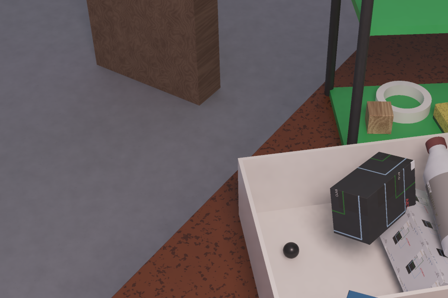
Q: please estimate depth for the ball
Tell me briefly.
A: 1.117m from the camera.
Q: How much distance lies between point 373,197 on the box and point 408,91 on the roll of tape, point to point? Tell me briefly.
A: Looks like 0.477m.
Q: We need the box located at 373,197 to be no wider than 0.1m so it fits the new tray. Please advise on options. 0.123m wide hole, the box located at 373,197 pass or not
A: Yes.
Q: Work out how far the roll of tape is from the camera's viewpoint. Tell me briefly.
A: Somewhere near 1.438m.
